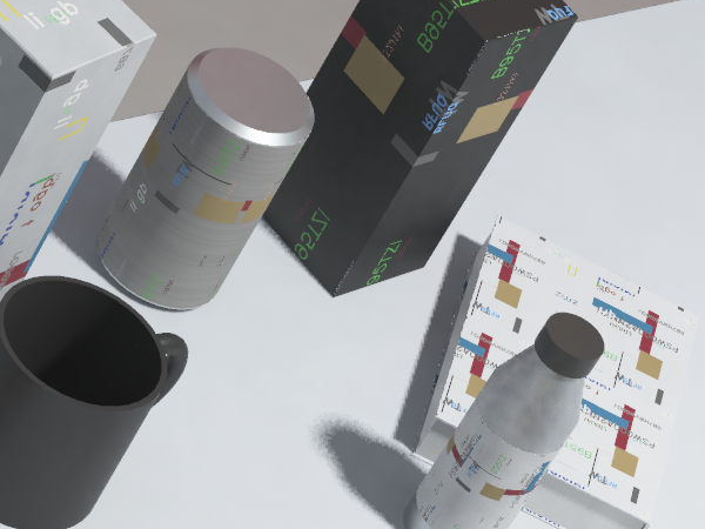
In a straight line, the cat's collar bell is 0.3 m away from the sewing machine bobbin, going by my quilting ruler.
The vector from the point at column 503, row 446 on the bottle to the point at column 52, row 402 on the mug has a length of 0.2 m.
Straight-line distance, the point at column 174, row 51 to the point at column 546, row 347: 1.5 m.
